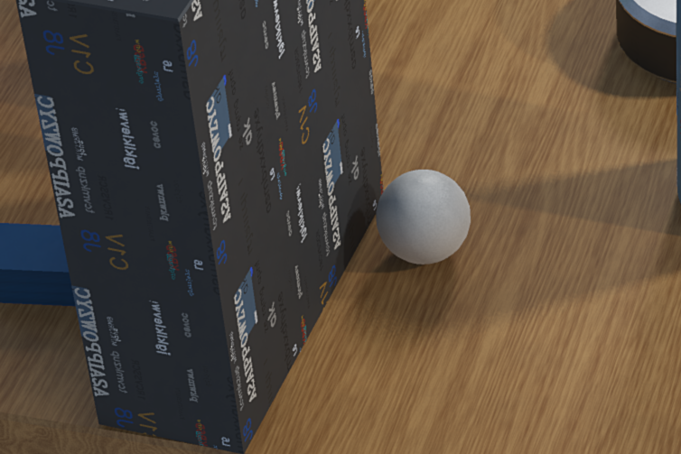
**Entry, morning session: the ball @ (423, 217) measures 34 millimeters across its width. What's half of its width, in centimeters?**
1.7cm

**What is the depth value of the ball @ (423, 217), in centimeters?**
101.8cm

